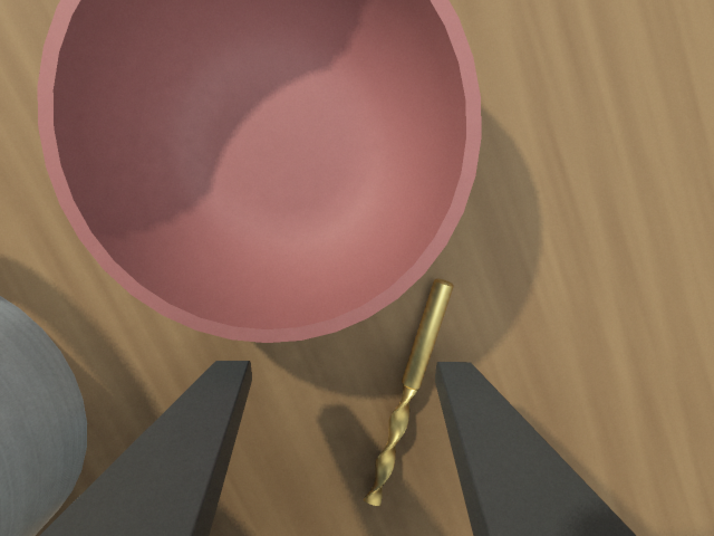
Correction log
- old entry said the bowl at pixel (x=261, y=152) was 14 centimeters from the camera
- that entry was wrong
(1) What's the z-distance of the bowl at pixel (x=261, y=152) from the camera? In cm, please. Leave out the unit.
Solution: 10.8
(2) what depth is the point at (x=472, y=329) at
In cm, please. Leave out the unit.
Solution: 12.2
